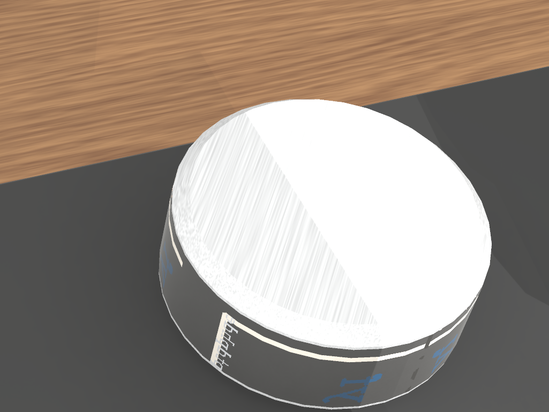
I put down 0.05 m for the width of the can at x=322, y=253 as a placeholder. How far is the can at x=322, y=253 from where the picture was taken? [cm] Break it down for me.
Real size ≈ 8.2 cm
Opposite edges: (166, 215), (478, 293)
Apparent size = √((478 - 166)² + (293 - 215)²) = 322 px
Focal length ≈ 1580 px
Depth = focal length × real size / apparent size = 1580 × 8.2 / 322 = 40.2 cm
